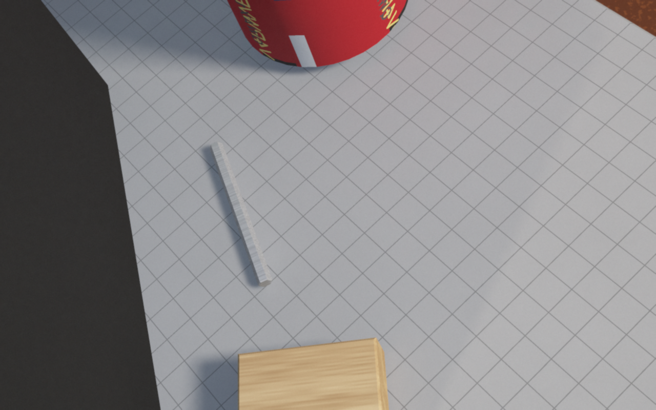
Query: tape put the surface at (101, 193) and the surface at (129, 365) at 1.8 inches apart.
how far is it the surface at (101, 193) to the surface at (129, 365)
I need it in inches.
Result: 1.8
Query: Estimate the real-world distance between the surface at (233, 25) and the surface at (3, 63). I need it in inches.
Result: 3.3
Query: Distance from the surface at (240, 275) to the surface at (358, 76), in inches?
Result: 2.5
